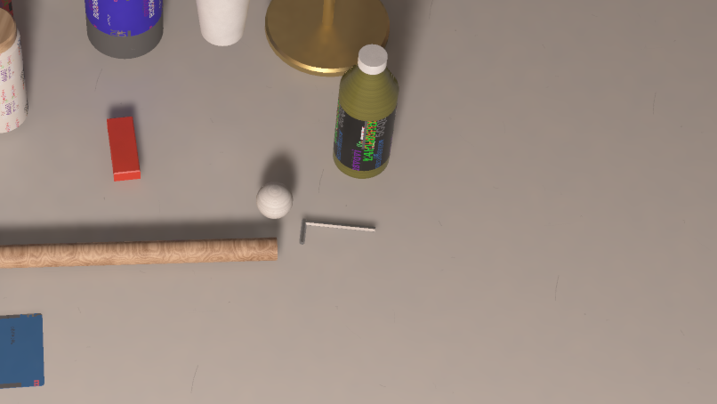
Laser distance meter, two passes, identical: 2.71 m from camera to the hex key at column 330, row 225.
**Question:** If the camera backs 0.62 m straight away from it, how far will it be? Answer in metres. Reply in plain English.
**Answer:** Going by the figure you gave, it's 3.33 m.

